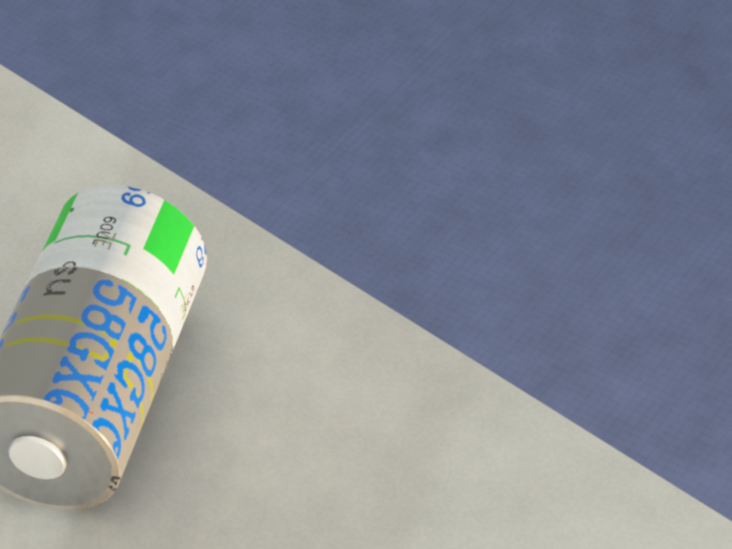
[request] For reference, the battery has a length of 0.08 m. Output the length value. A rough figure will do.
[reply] 0.08 m.
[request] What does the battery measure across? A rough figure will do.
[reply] 0.04 m.
